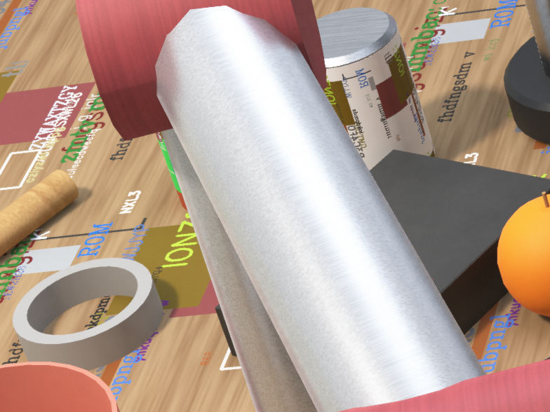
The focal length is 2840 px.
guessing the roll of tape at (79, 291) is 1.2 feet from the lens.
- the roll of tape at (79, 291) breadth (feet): 0.3
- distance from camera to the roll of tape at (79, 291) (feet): 6.2
